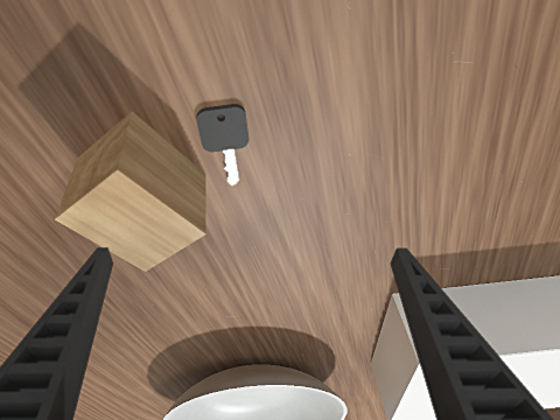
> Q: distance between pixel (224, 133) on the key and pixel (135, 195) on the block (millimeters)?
approx 56 millimeters
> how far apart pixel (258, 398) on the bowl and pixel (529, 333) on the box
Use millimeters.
Around 271 millimeters, point to point.
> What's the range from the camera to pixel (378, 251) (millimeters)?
Depth: 288 millimeters.
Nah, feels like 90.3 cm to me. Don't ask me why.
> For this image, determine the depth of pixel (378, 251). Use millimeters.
Pixel (378, 251) sits about 288 millimeters away.
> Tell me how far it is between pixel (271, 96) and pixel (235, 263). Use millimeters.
Around 127 millimeters, point to point.
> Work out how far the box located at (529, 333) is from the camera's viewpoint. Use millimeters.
About 304 millimeters from the camera.
